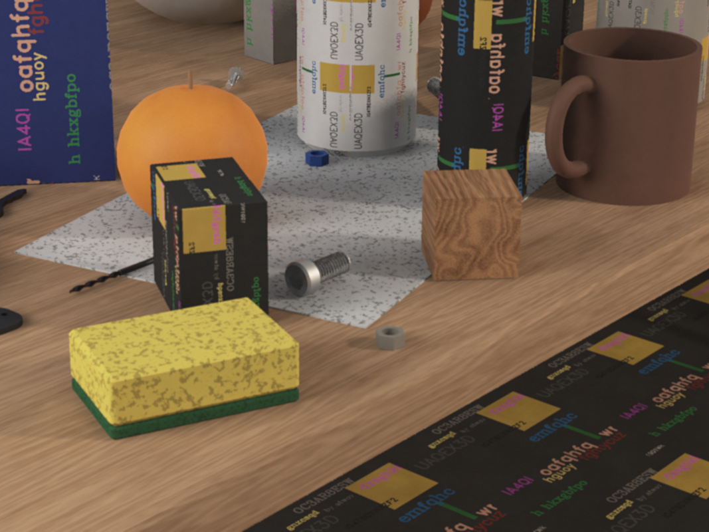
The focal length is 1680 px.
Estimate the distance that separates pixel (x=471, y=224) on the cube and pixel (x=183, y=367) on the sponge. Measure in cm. 21.2 centimeters.
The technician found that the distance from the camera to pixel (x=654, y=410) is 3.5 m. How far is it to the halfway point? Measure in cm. 175 centimeters.
